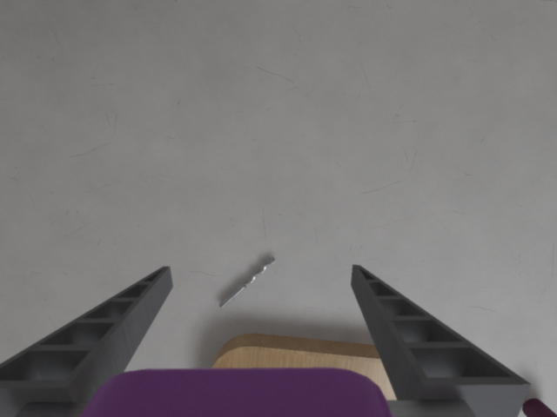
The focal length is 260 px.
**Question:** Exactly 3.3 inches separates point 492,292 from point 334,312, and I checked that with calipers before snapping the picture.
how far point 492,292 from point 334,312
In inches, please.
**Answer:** 3.3 inches.

